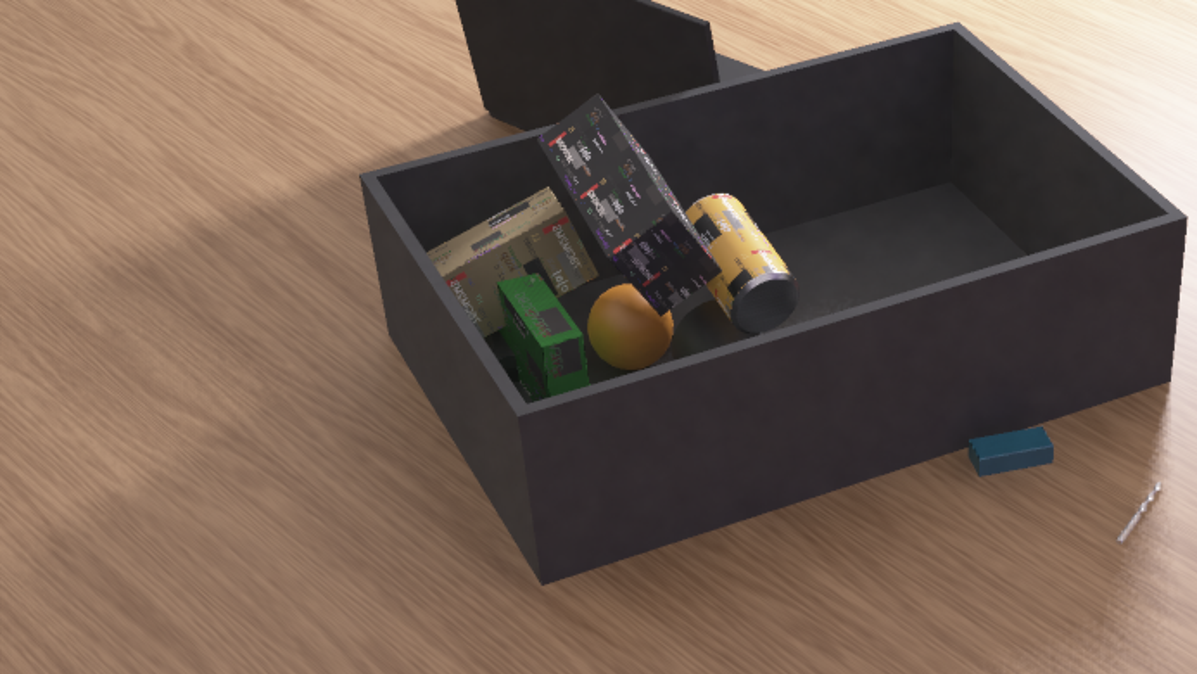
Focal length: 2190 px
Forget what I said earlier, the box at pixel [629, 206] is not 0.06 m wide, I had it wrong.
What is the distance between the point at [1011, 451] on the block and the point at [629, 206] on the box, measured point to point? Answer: roughly 0.38 m
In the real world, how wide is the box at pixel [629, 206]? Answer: roughly 0.07 m
